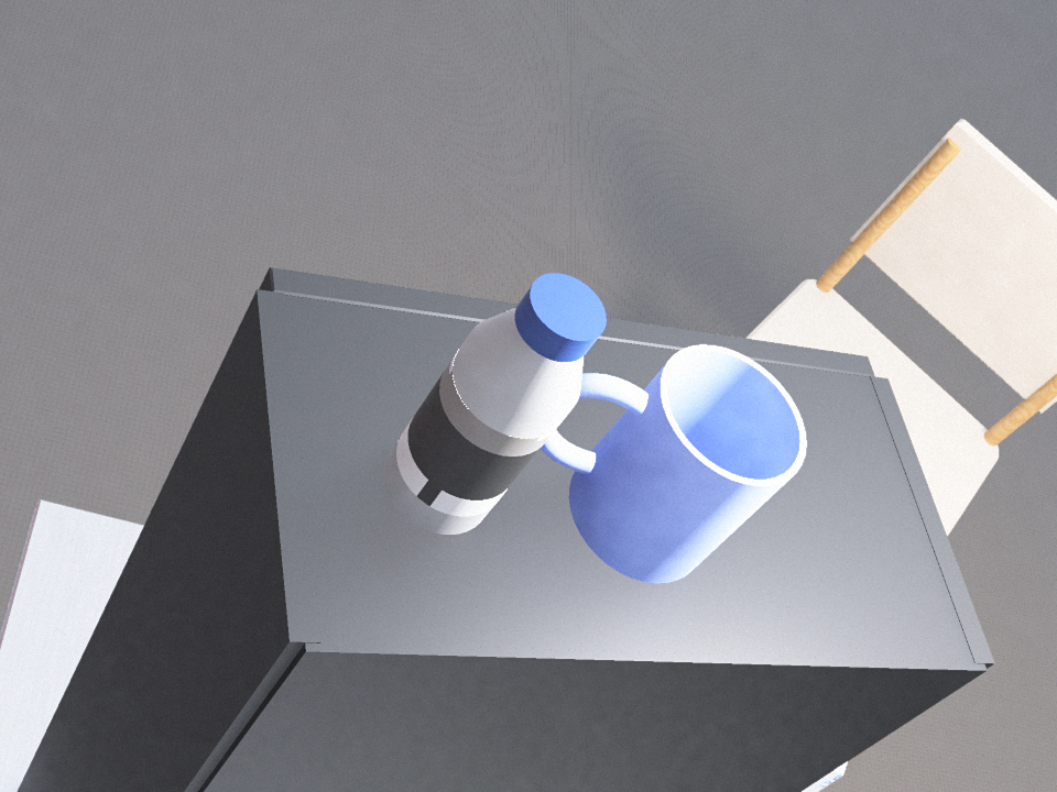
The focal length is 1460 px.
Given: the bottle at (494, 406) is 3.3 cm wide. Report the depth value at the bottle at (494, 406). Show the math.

Actual span ≈ 3.3 cm (given)
Endpoints: (449, 364), (546, 440)
Apparent span = √((546 − 449)² + (440 − 364)²) = 123 px
Depth = focal length × actual span / apparent span = 1460 × 3.3 / 123 = 39.2 cm
